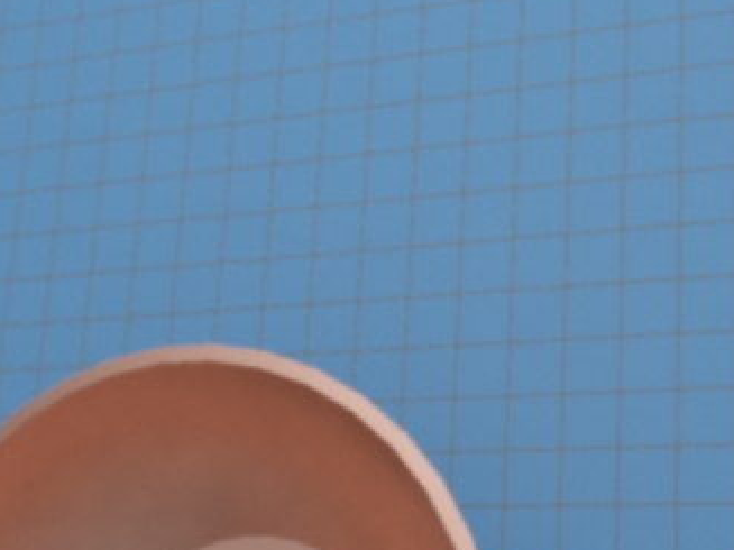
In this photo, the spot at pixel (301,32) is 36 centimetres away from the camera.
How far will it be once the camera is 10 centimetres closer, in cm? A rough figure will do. 26 centimetres
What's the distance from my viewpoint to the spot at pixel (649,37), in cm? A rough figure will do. around 33 centimetres
